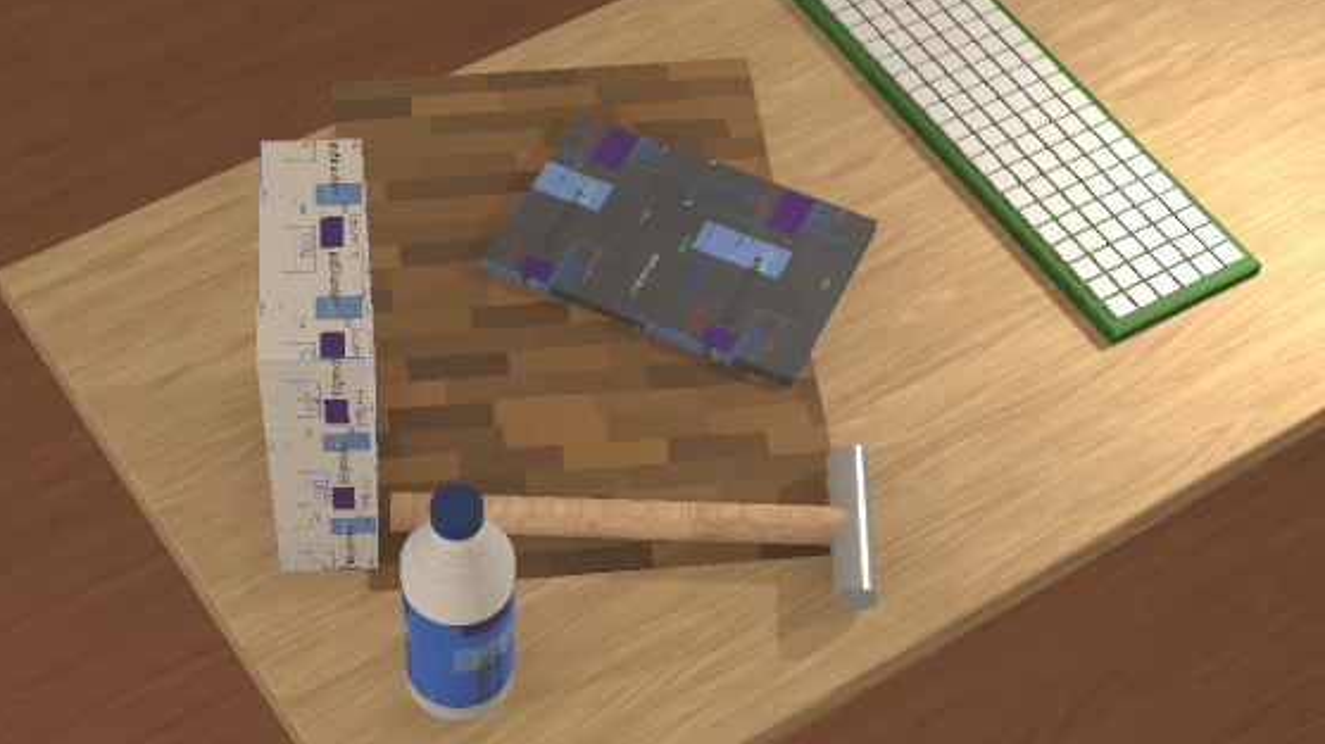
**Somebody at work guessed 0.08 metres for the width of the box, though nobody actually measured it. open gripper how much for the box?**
0.06 metres.

